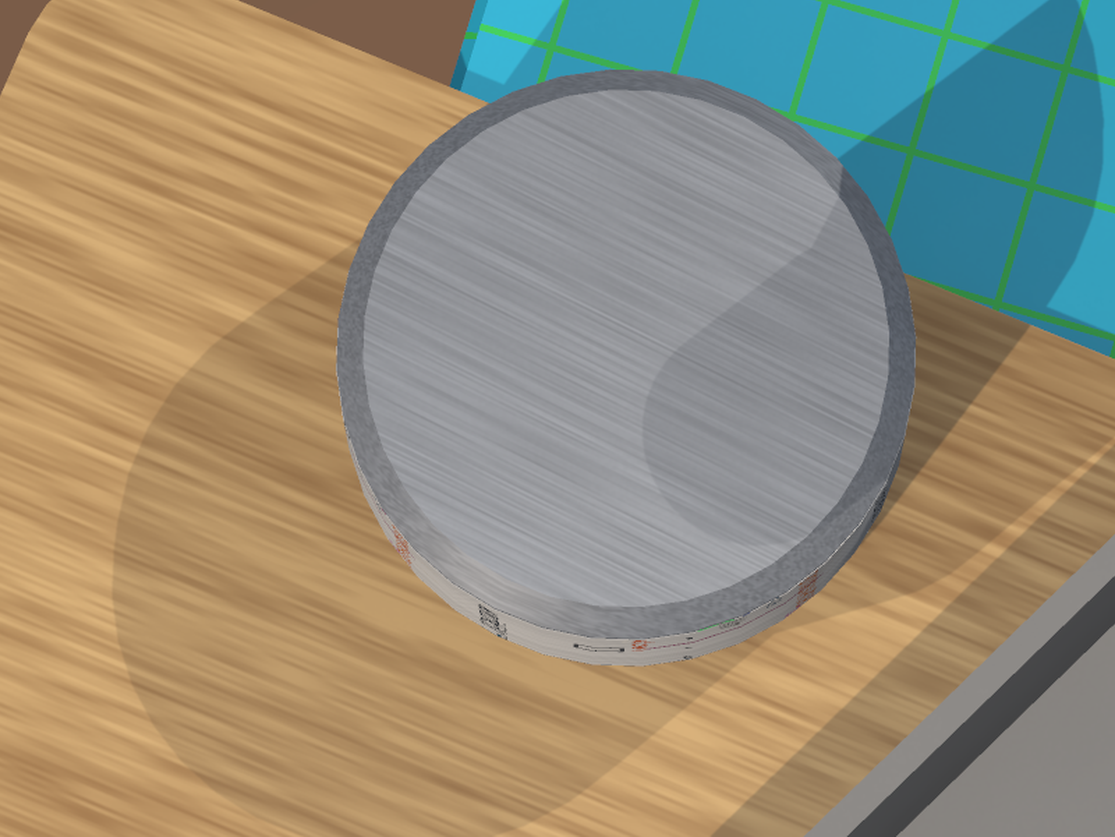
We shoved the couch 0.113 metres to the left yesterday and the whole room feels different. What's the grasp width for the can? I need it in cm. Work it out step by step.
Distance ≈ 111.4 cm
Opposite edges: (341, 408), (914, 326)
Size in the image = √((914 − 341)² + (408 − 326)²) = 579 px
Focal length ≈ 7620 px
Physical size = distance × size in the image / focal length = 111.4 × 579 / 7620 = 8.5 cm
